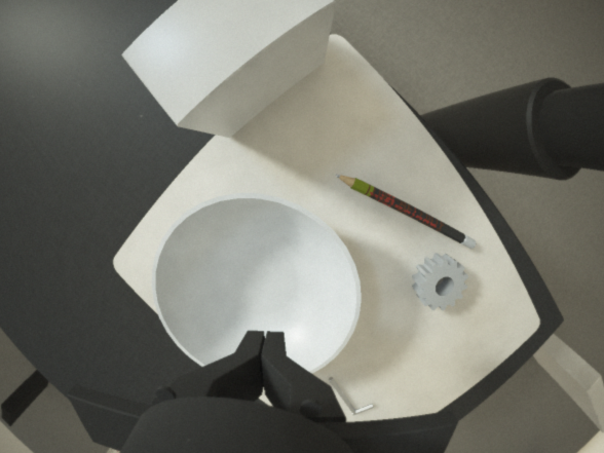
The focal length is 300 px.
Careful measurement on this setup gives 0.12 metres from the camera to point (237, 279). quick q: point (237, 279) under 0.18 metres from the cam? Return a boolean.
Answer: true
